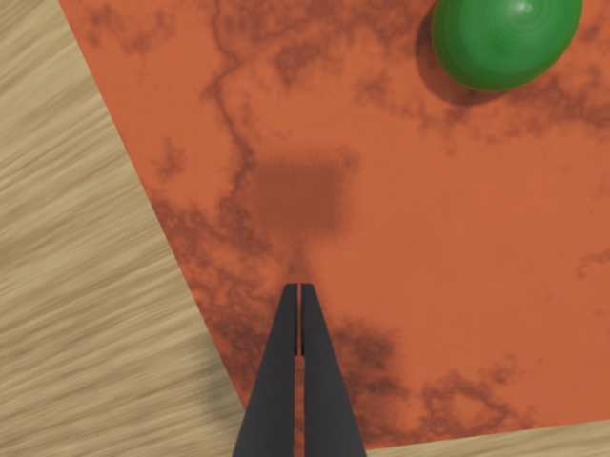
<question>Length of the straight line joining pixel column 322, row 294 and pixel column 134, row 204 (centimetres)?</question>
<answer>13.4 centimetres</answer>
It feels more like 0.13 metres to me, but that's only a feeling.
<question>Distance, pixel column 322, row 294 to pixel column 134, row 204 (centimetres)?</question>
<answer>13.4 centimetres</answer>
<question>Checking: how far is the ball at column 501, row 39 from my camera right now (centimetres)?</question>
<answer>14.6 centimetres</answer>
